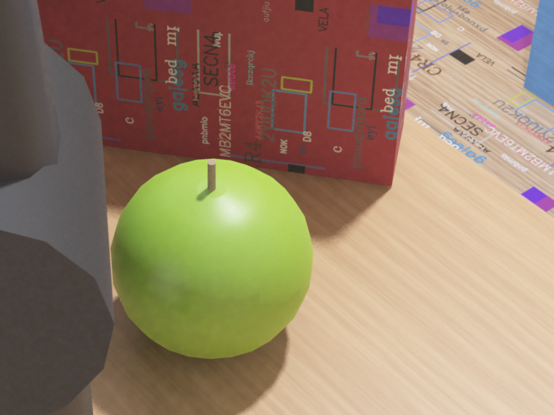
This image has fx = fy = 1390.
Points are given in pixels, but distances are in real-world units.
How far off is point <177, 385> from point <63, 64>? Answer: about 17.1 cm
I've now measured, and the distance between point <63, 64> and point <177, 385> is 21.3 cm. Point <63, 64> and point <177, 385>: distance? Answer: 21.3 cm
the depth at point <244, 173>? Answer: about 53.1 cm
